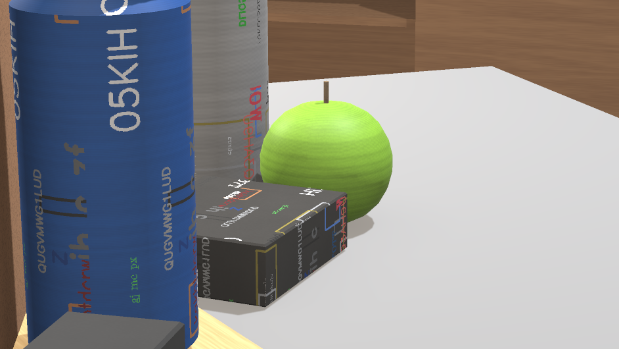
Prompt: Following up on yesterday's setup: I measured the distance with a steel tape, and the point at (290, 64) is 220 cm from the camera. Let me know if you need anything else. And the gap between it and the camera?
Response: The camera depth at the point at (290, 64) is 220 cm.

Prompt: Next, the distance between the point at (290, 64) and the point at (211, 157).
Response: Between the point at (290, 64) and the point at (211, 157), the distance is 149.6 cm.

